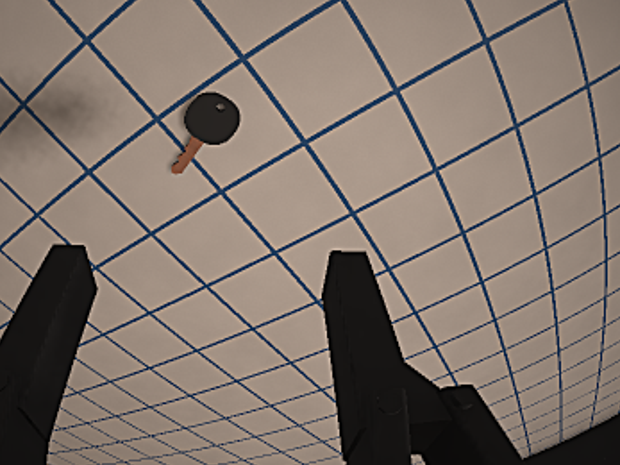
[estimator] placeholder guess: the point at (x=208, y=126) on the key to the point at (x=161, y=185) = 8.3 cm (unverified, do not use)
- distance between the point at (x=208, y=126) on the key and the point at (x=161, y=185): 4.5 cm
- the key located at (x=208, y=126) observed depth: 19.8 cm
